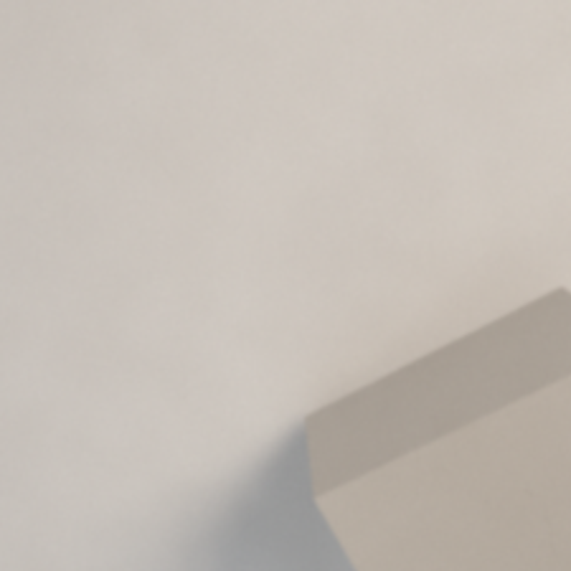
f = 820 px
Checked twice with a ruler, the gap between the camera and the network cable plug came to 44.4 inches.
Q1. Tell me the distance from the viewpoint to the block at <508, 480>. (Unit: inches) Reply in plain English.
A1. Maybe 5 inches.

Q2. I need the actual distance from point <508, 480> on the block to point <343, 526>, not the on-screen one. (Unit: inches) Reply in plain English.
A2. approx 1.1 inches

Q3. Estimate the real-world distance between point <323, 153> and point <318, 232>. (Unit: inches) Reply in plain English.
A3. Somewhere around 0.5 inches.

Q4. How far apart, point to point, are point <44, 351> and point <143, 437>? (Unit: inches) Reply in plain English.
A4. About 1 inch, straight-line.

